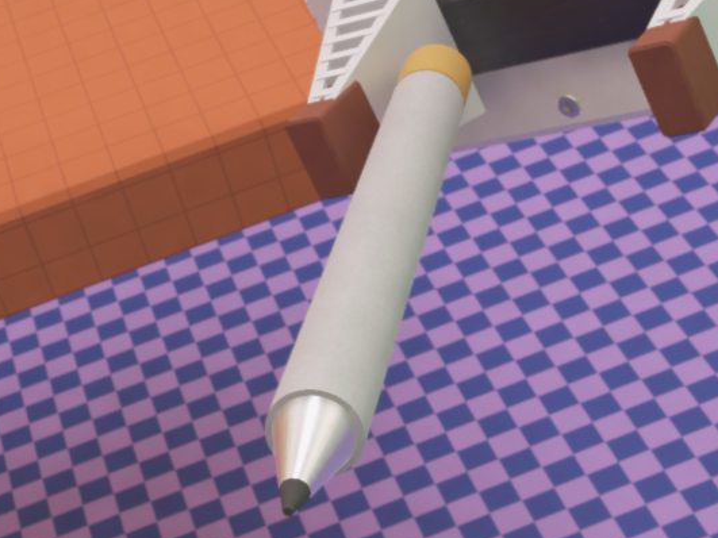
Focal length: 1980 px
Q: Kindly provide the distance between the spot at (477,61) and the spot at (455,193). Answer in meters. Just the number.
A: 1.633
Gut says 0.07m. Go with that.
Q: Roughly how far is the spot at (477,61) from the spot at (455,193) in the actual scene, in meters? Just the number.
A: 1.633
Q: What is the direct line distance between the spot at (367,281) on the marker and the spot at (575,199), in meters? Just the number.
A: 1.688
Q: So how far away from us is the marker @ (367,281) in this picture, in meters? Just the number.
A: 0.267
